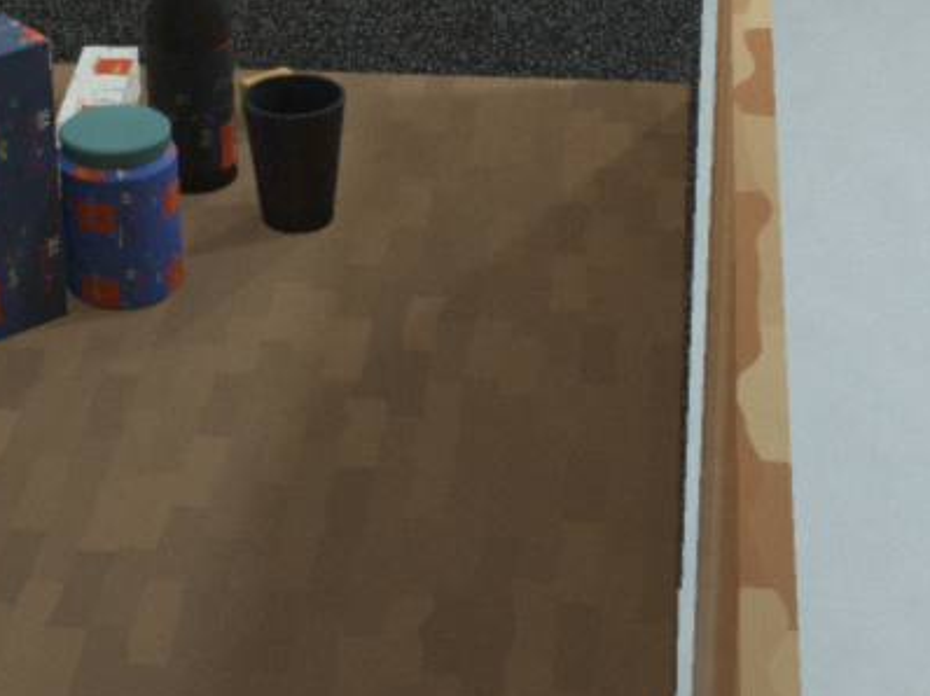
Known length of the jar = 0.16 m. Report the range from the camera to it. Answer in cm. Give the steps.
Actual size = 16.0 cm, as given
Opposite edges: (114, 106), (126, 309)
Size in pixels = sqrt((126 - 114)^2 + (309 - 106)^2) = 203 px
Focal length ≈ 2720 px
Distance = focal length * actual size / size in pixels = 2720 * 16.0 / 203 = 214.4 cm
